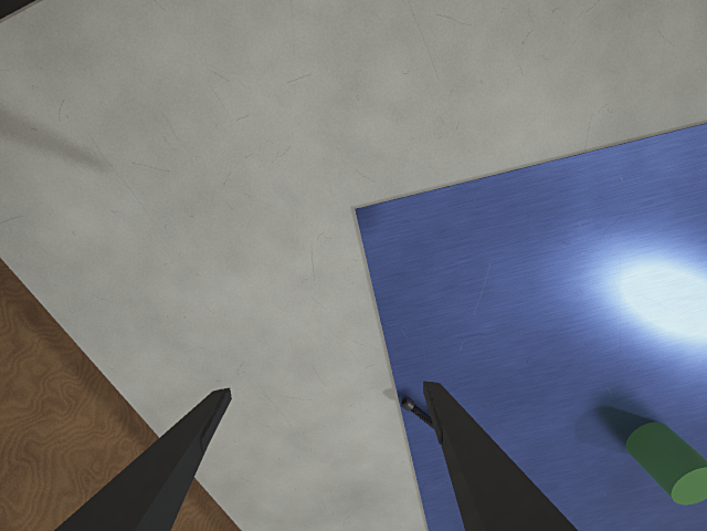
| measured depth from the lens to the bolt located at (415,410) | 22 cm. |
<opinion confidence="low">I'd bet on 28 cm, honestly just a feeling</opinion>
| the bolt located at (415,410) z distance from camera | 22 cm. |
